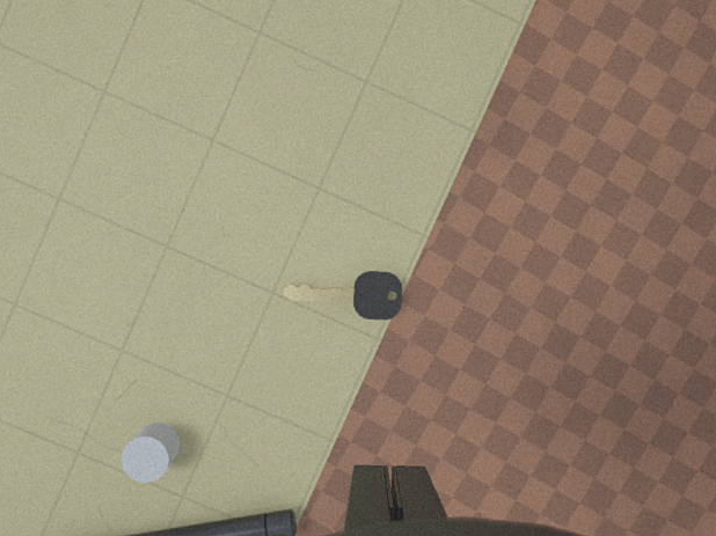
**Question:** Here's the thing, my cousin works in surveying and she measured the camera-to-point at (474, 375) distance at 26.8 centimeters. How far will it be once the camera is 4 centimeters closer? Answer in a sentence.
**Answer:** That comes to 22.8 centimeters.

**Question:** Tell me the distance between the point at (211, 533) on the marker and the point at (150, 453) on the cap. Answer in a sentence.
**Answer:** It comes to 4.2 centimeters.

